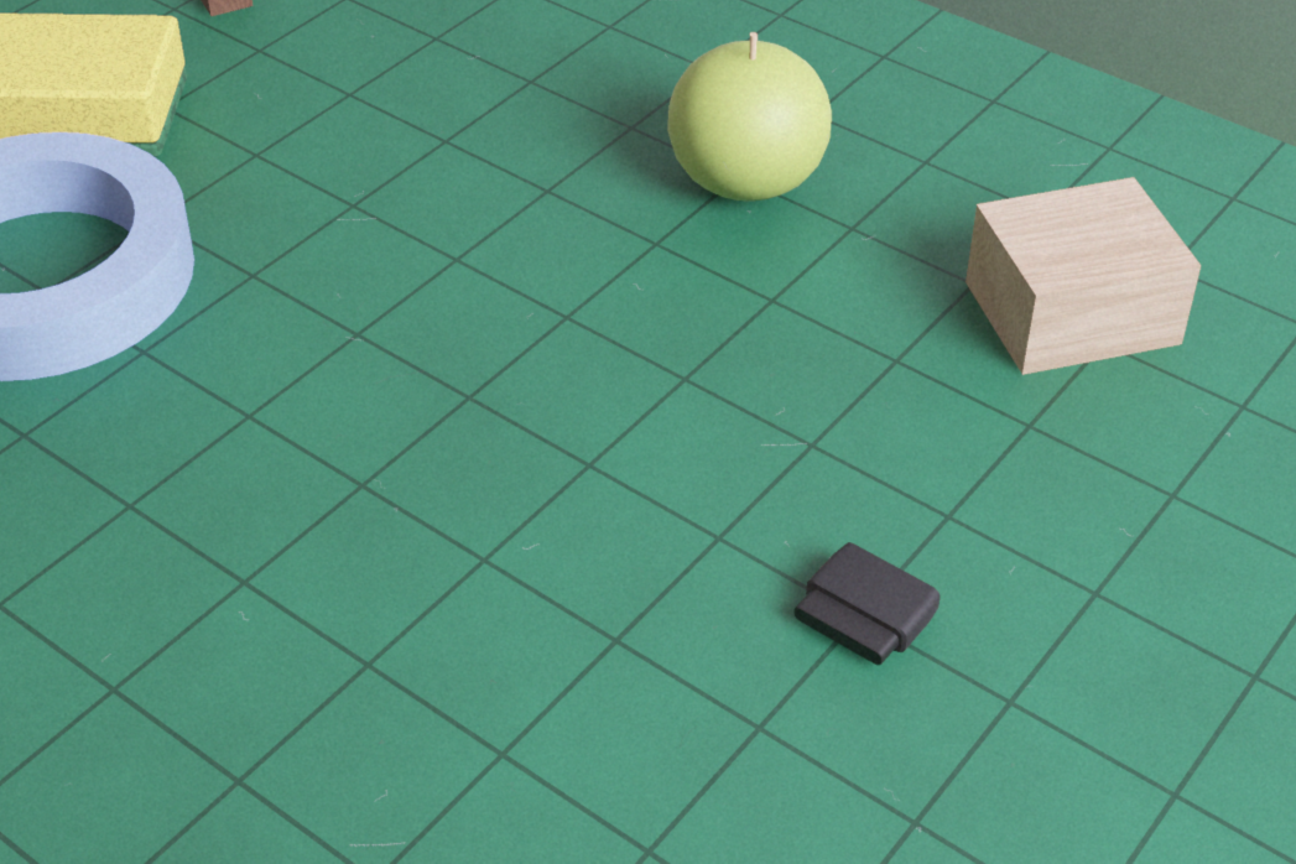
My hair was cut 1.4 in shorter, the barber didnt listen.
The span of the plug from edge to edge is 1.4 in.
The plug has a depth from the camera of 23.2 in.
